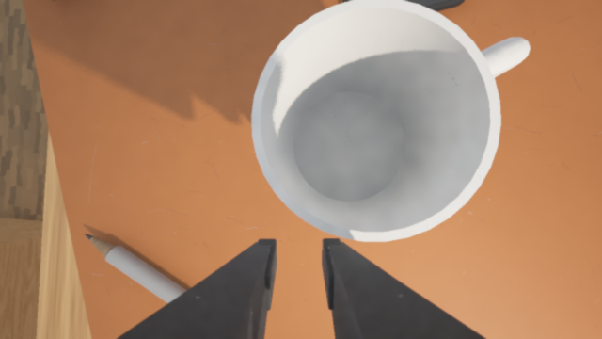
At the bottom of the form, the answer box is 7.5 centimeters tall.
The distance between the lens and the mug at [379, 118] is 17 centimeters.
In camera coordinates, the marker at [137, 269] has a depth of 18 centimeters.
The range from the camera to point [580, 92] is 16 centimeters.
